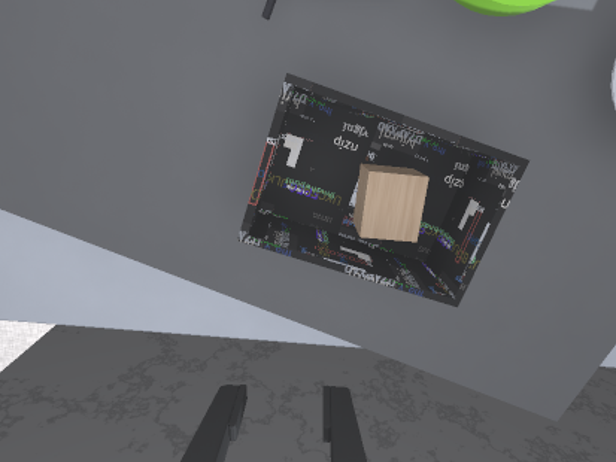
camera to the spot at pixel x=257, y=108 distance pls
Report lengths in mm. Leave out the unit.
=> 246
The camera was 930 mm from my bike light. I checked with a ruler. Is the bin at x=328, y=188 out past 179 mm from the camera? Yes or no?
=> yes
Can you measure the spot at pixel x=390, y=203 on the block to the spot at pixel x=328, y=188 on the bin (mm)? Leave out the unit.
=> 50
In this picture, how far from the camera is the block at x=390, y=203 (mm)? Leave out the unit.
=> 227
